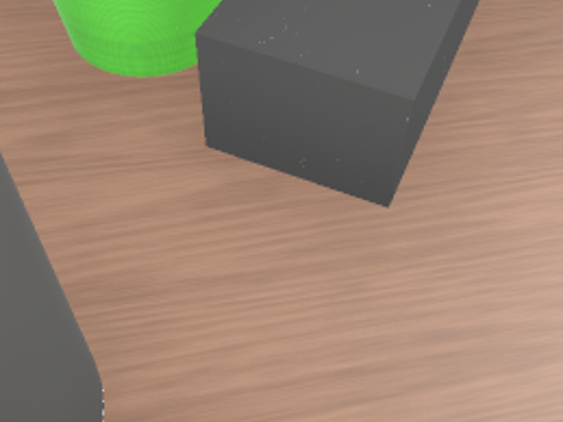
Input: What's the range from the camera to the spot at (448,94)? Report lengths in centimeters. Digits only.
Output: 22.9
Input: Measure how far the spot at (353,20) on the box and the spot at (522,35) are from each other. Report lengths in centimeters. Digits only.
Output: 9.9
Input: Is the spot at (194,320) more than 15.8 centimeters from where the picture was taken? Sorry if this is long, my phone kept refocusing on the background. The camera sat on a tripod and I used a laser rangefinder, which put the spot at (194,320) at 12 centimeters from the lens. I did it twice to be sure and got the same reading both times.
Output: no
